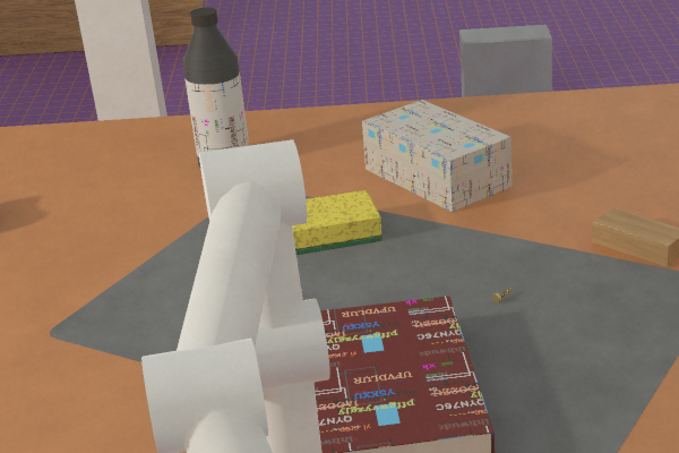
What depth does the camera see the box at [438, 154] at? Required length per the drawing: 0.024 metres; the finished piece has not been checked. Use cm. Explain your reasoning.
Actual size ≈ 18.8 cm
Endpoints: (362, 124), (511, 186)
Apparent size = √((511 - 362)² + (186 - 124)²) = 161 px
Focal length ≈ 1290 px
Distance = focal length × actual size / apparent size = 1290 × 18.8 / 161 = 150.6 cm
